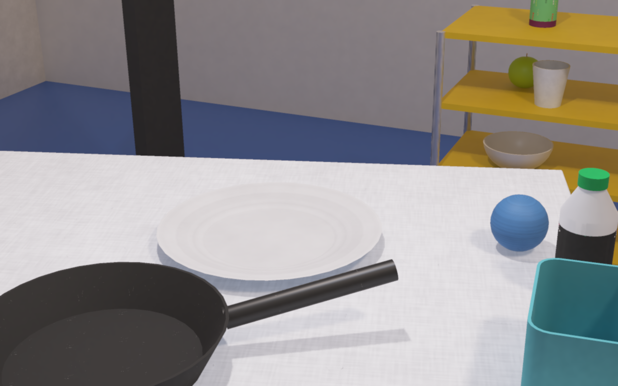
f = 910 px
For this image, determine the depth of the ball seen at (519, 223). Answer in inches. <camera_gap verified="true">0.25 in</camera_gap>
I think there's been a mix-up: it looks like 40.2 in, not 0.25 in.
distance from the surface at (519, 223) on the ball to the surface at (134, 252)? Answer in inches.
roughly 17.6 in
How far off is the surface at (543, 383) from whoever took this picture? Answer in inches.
roughly 29.9 in
